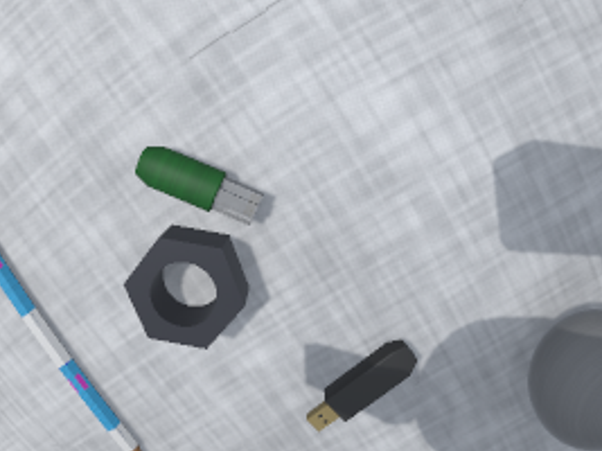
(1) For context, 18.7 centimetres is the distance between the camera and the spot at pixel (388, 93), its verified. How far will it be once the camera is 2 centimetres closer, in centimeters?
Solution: That comes to 16.7 centimetres.
